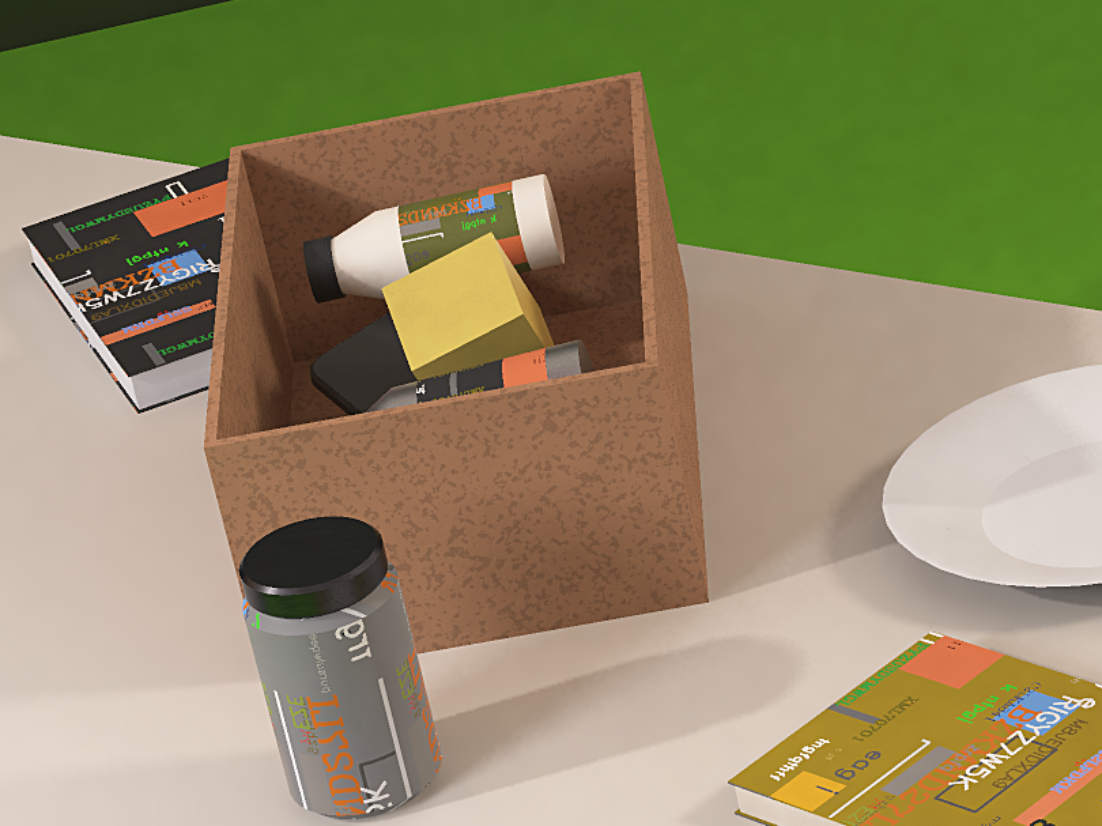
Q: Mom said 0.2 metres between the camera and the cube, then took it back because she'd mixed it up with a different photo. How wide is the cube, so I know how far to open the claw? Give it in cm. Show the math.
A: Distance from the camera: about 256.3 cm
Opposite edges: (399, 336), (525, 287)
Span in the image = sqrt((525 - 399)^2 + (336 - 287)^2) = 135 px
Focal length: about 5710 px
Physical span = distance from the camera * span in the image / focal length = 256.3 * 135 / 5710 = 6.1 cm
